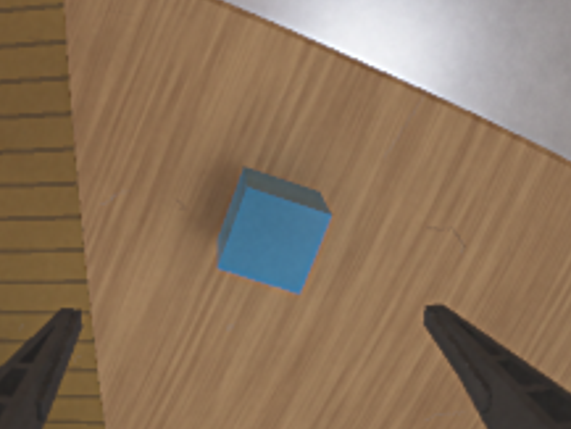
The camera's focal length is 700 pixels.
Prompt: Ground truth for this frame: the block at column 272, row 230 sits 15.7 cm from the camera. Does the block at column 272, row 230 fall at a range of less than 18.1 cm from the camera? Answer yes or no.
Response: yes

